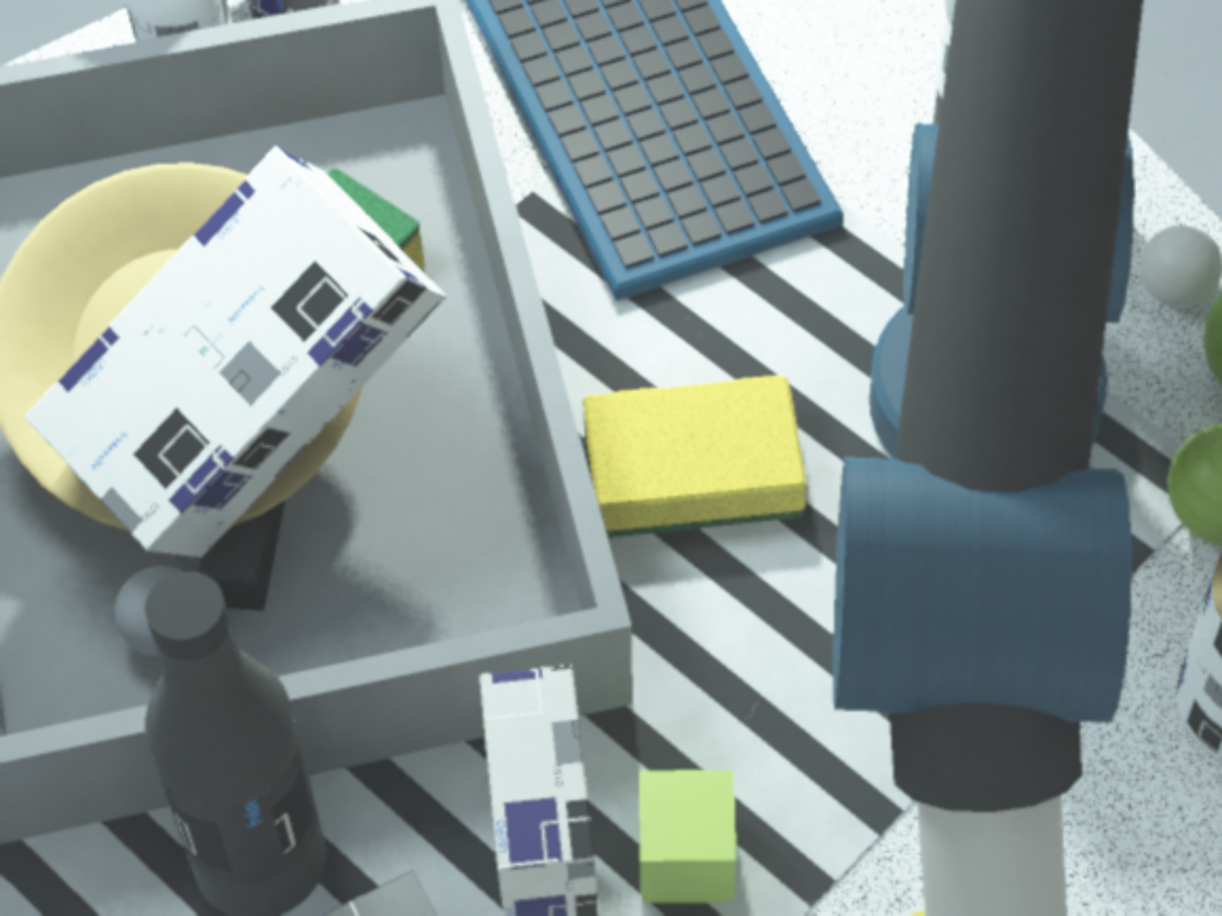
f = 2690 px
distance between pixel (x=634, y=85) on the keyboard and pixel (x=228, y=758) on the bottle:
51.4 centimeters.
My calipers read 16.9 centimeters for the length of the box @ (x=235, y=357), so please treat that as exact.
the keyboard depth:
139.8 centimeters.
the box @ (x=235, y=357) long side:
16.9 centimeters.
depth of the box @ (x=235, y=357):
116.4 centimeters.
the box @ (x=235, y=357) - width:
9.9 centimeters.
